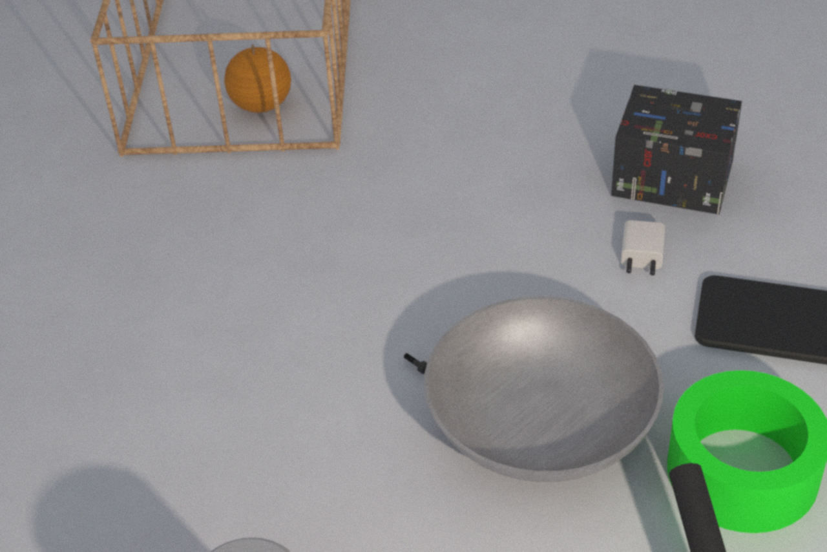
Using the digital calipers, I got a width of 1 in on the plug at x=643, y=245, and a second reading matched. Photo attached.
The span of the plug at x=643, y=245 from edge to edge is 1 in.
